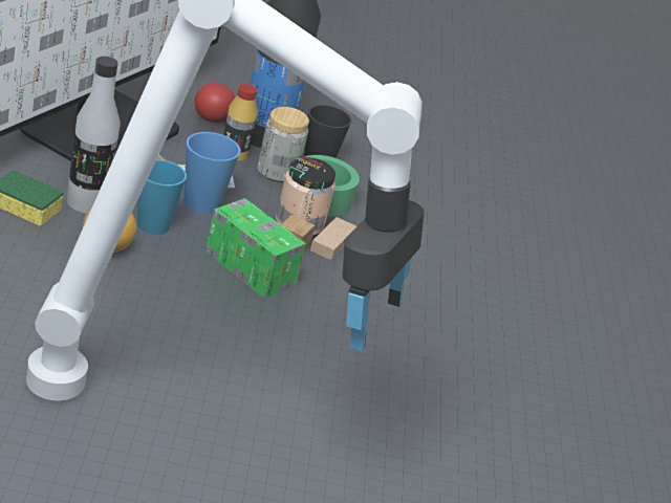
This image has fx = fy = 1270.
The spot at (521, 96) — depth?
Approximately 8.1 feet.
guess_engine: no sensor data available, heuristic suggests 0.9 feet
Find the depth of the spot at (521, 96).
Approximately 8.1 feet.
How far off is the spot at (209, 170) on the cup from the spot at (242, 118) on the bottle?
Approximately 0.6 feet.
